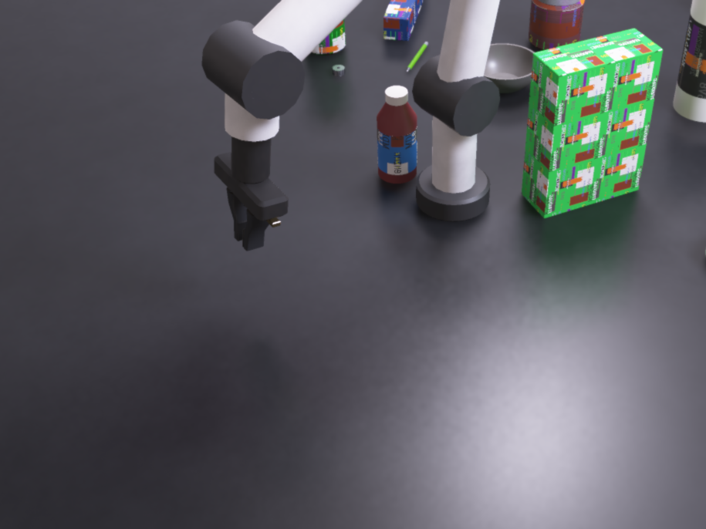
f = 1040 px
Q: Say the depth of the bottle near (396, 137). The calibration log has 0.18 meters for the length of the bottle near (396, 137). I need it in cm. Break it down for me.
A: Real size = 18.0 cm (given)
Edges: (396, 85), (396, 183)
Apparent size = 183 - 85 = 98 px
Depth = focal length * real size / apparent size = 1040 * 18.0 / 98 = 191.0 cm
